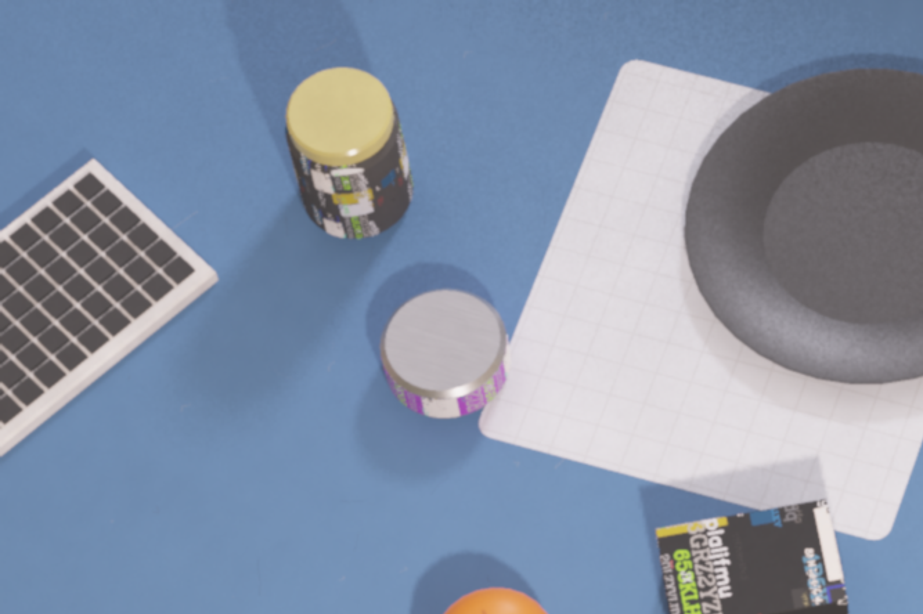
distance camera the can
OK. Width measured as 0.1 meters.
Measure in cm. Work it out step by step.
True size ≈ 10.0 cm, as given
Edge pixels: (381, 353), (509, 353)
Size in pixels = 509 − 381 = 128 px
Focal length ≈ 4620 px
Depth = focal length × true size ÷ size in pixels = 4620 × 10.0 ÷ 128 = 360.9 cm
